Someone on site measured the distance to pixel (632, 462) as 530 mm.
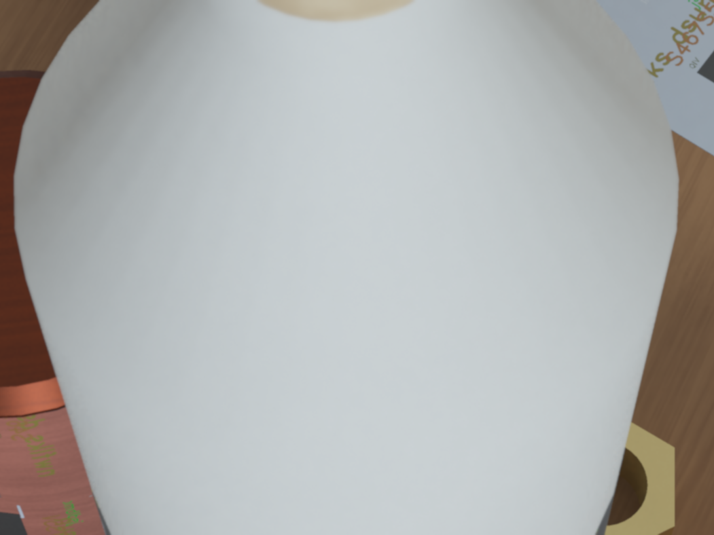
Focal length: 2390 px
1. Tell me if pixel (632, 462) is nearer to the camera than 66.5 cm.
Yes.
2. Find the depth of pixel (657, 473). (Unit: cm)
52.4 cm.
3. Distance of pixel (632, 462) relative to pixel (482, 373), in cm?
24.8 cm.
